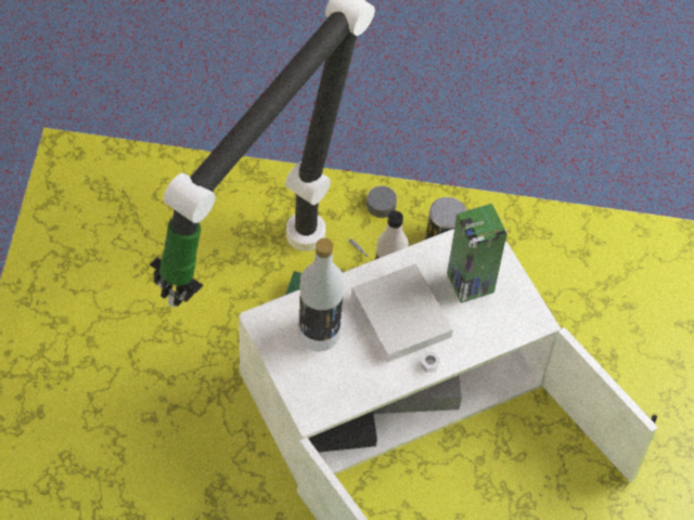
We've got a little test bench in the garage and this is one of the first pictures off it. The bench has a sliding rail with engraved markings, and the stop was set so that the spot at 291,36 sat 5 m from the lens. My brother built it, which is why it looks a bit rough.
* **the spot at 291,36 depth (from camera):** 5 m
